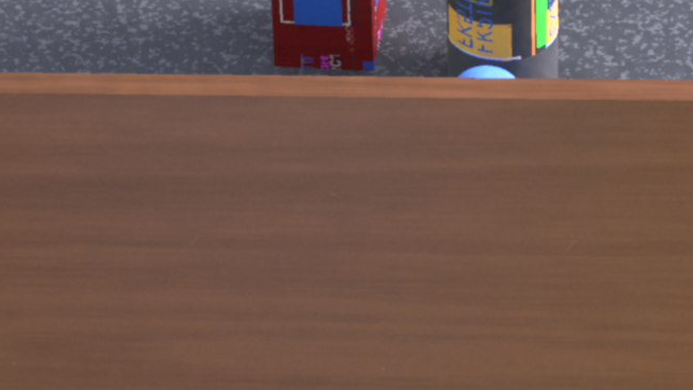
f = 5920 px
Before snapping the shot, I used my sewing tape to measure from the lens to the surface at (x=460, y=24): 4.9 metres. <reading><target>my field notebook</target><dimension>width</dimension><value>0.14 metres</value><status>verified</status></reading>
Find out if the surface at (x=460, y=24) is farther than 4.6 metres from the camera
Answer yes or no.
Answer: Yes.
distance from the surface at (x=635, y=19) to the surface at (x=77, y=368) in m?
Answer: It comes to 1 metre.
